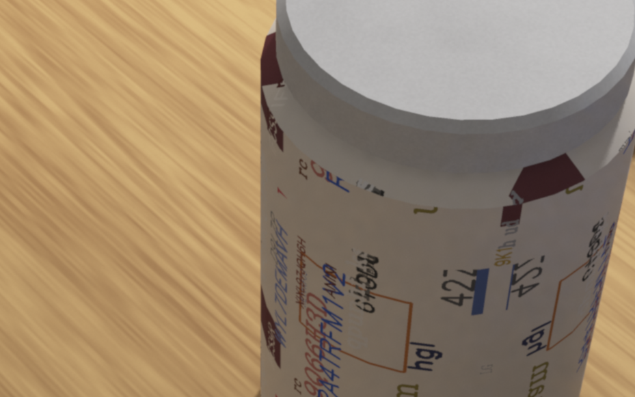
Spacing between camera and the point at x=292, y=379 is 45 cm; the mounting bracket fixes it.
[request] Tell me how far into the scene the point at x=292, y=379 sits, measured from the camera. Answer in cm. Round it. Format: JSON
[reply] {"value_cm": 45}
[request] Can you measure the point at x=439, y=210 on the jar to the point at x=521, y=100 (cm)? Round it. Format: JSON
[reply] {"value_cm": 3}
